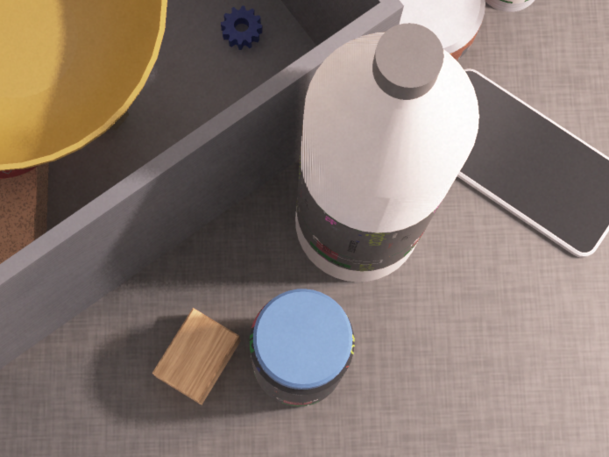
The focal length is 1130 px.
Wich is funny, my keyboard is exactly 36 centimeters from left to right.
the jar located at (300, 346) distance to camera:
65 centimeters
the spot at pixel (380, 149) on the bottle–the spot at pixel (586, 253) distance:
30.3 centimeters
